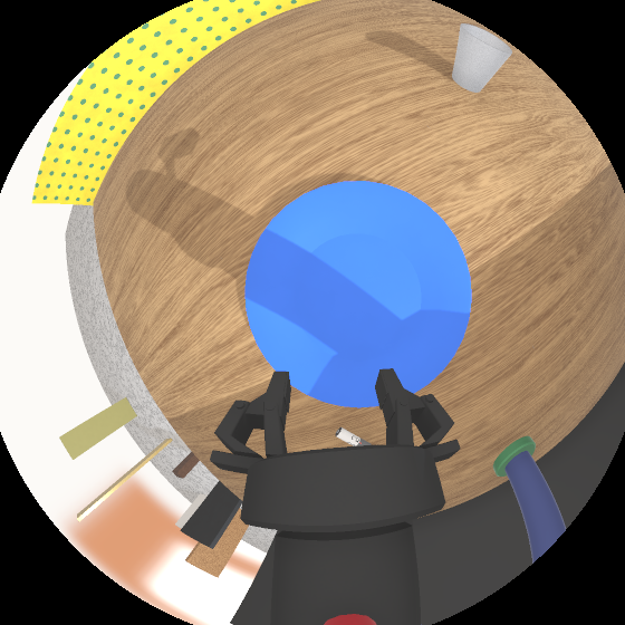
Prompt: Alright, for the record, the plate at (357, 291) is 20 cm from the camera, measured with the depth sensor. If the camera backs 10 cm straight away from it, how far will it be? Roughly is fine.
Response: 30 cm

